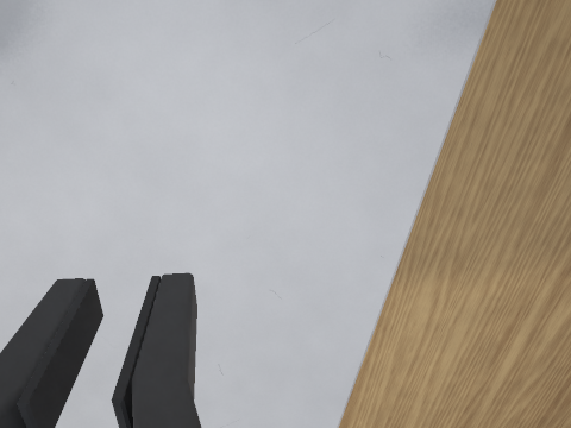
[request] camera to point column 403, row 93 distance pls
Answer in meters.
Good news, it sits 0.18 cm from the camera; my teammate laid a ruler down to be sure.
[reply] That 0.18 cm doesn't fit this picture. I'd estimate 0.176 m.
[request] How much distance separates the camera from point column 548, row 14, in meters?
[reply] 0.787 m.
